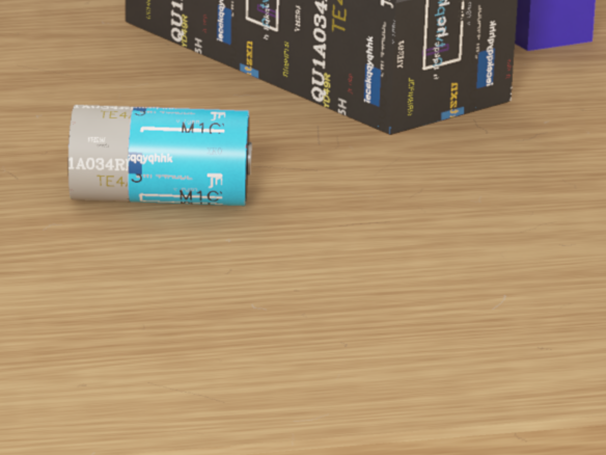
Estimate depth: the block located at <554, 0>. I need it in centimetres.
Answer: Approx. 106.6 cm
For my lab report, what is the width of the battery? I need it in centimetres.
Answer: Approx. 3.2 cm
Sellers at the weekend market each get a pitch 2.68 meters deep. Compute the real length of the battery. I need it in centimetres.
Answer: Approx. 6.3 cm
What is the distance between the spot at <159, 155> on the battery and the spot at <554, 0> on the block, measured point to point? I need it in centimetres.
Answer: Approx. 24.6 cm
